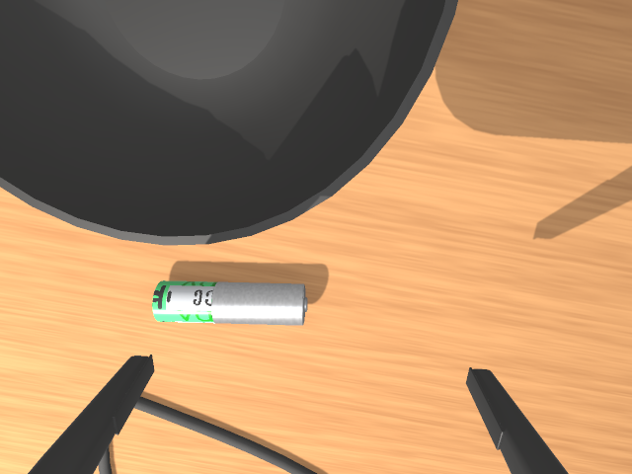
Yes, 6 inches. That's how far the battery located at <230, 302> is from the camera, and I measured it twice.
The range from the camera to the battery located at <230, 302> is 6 inches.
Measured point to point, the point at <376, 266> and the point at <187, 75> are 4 inches apart.
